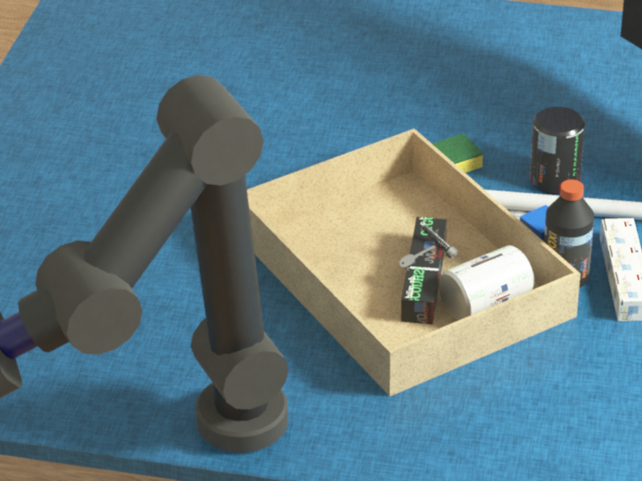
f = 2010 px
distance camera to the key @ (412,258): 274 centimeters.
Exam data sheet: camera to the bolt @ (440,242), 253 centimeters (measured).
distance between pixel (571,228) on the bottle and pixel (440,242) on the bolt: 17 centimeters.
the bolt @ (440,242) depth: 253 centimeters.
